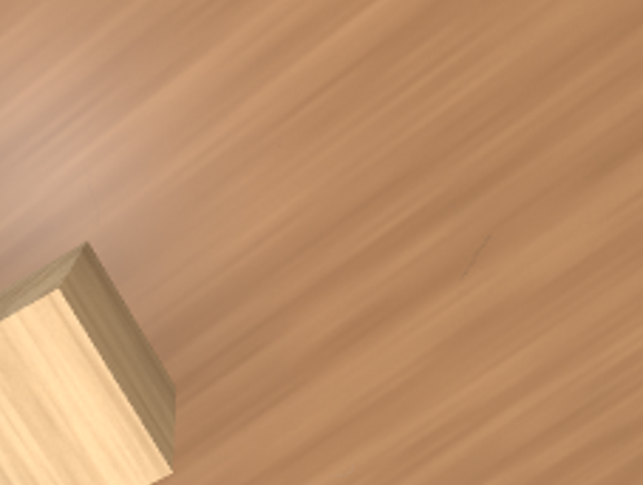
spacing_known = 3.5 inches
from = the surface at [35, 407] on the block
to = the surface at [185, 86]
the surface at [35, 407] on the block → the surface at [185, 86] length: 3.5 inches.
